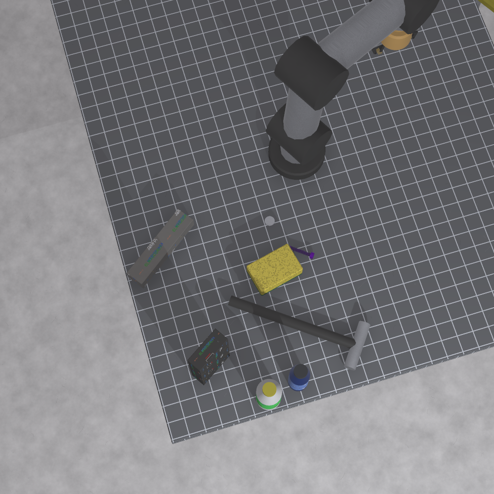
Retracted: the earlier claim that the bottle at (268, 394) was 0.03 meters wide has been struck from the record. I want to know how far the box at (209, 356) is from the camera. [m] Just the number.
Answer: 2.06
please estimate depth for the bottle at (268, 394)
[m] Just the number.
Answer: 2.1
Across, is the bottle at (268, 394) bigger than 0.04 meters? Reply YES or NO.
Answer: YES
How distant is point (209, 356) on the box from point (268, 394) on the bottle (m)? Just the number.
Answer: 0.16
